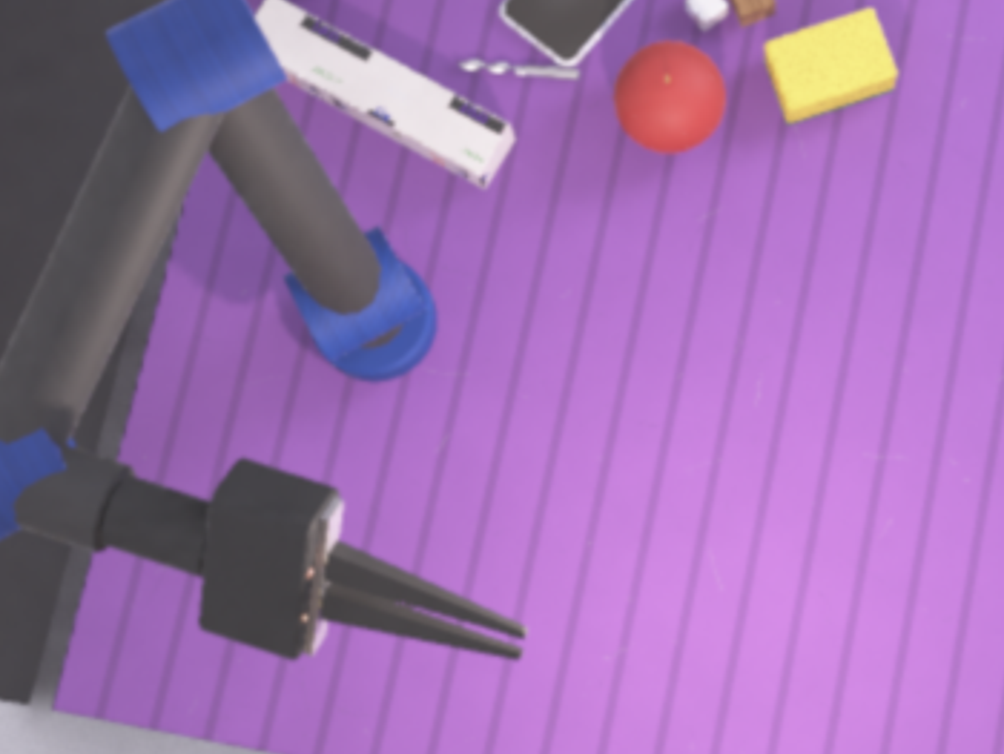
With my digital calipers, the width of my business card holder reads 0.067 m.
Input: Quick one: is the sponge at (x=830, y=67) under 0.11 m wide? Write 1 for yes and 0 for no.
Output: 1
